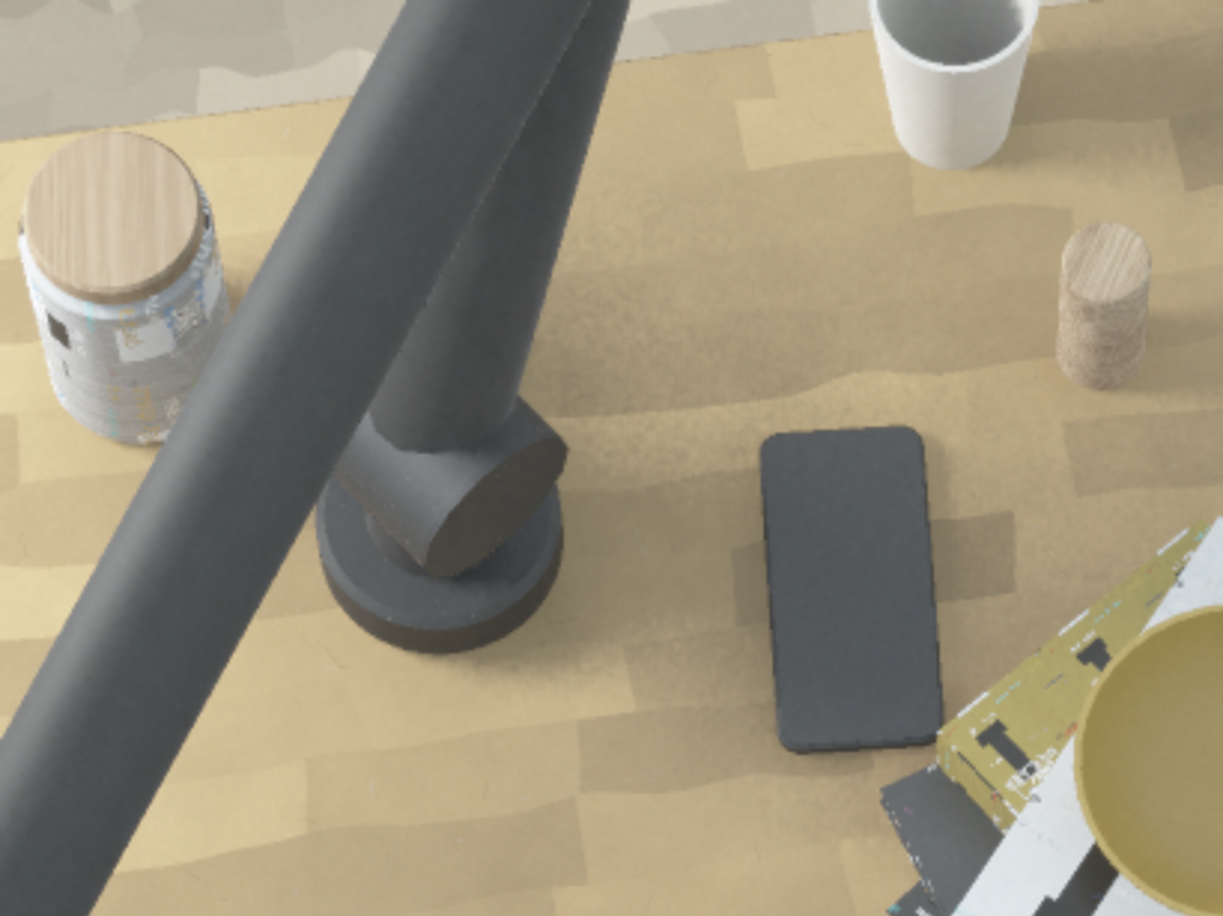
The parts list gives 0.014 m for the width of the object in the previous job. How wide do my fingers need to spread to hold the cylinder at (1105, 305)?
0.04 m
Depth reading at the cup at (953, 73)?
3.19 m
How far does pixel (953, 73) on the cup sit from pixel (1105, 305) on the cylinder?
0.11 m
